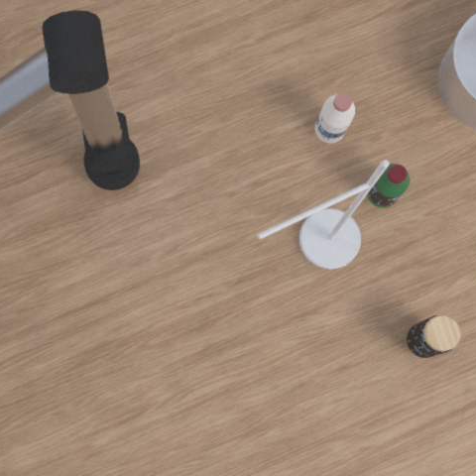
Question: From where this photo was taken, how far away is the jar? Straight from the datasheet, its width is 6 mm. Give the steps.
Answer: 6 mm can't be right, so I'll go by the picture.
True size ≈ 5.9 cm
Endpoints: (425, 319), (441, 353)
Size in the image = √((441 - 425)² + (353 - 319)²) = 38 px
Focal length ≈ 940 px
Distance from the camera = focal length × true size / size in the image = 940 × 5.9 / 38 = 145.9 cm
